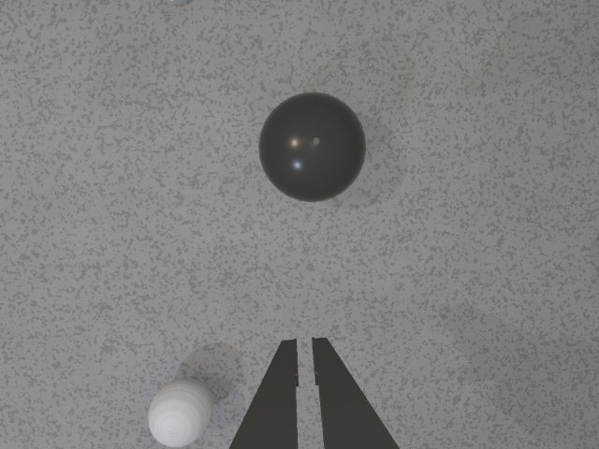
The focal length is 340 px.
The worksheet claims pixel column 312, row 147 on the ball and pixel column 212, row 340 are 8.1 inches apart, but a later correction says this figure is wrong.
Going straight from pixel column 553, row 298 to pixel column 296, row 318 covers 7.8 inches.
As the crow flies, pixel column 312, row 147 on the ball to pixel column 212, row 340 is 6.6 inches.
